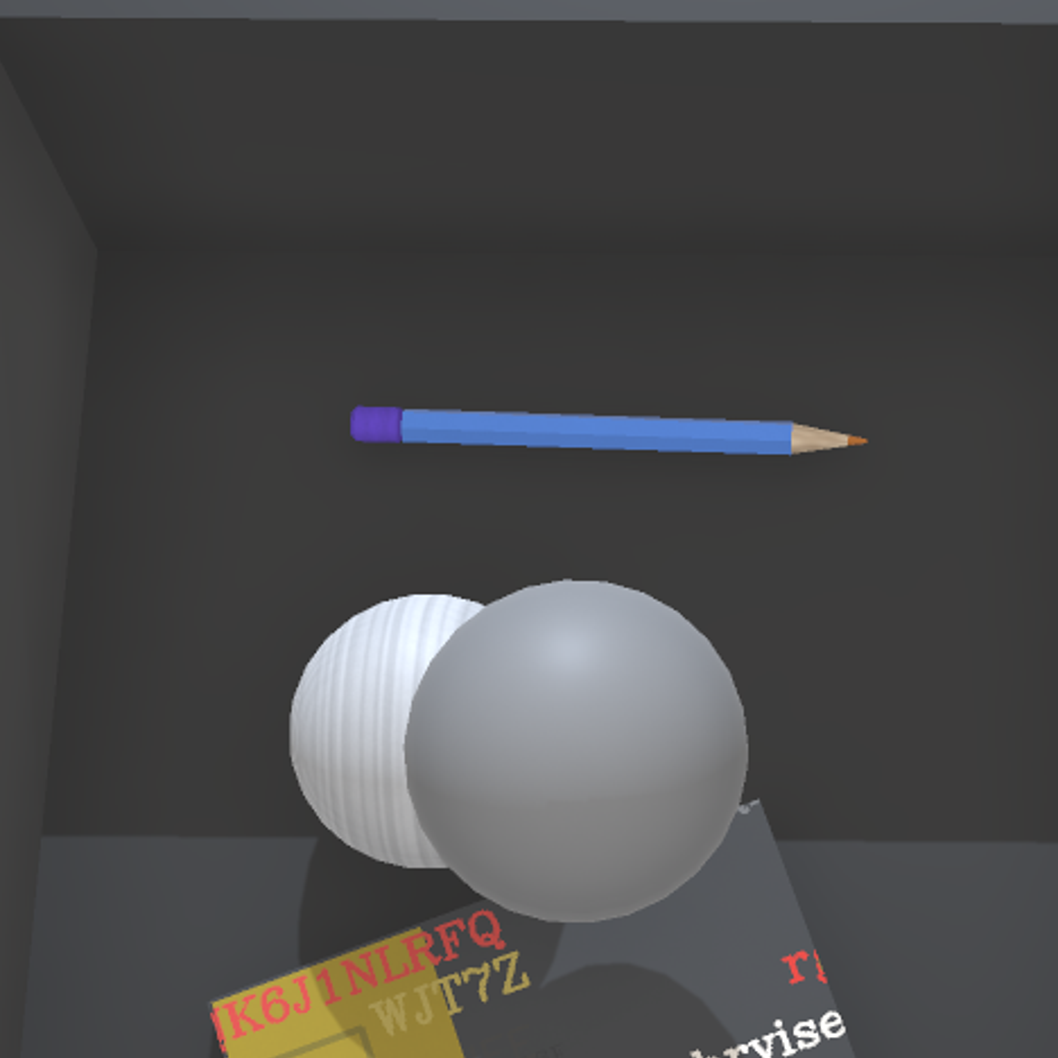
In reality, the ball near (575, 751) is 2.6 inches wide.
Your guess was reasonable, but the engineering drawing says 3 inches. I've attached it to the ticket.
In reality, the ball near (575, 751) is 3 inches wide.
